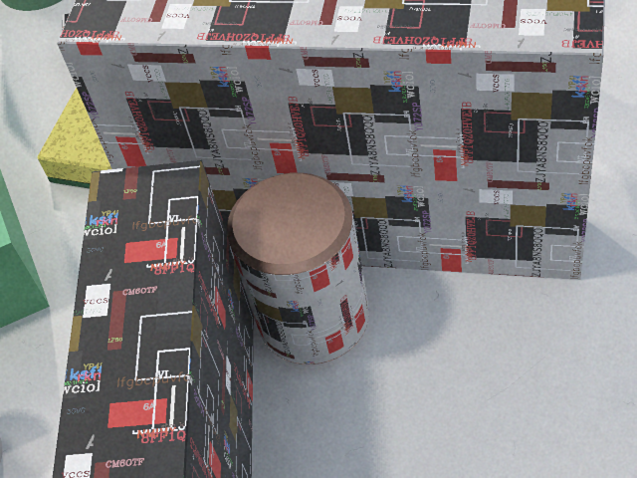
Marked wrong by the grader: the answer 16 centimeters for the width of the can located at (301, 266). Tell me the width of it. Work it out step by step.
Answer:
Distance from the camera ≈ 65.1 cm
Opposite edges: (241, 279), (360, 258)
Apparent size = √((360 - 241)² + (279 - 258)²) = 121 px
Focal length ≈ 1100 px
Actual size = distance from the camera · apparent size / focal length = 65.1 · 121 / 1100 = 7.2 cm
